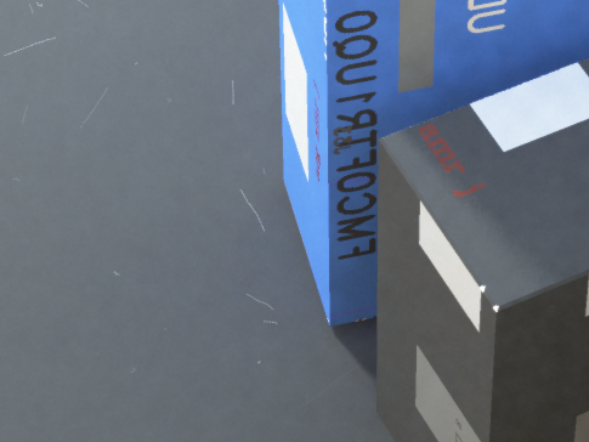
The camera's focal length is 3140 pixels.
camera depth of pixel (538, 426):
0.843 meters
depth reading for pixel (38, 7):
1.032 meters
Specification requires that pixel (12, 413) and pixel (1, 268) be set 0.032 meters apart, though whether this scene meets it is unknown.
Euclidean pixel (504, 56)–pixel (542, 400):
0.1 meters
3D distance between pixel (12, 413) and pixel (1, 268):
0.055 meters
